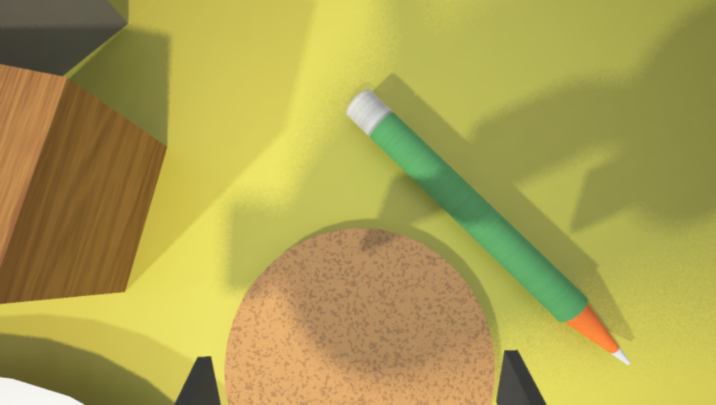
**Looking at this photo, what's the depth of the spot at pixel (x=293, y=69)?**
Estimated at 175 mm.

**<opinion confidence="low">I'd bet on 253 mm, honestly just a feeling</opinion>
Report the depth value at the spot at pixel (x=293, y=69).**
It's 175 mm away.

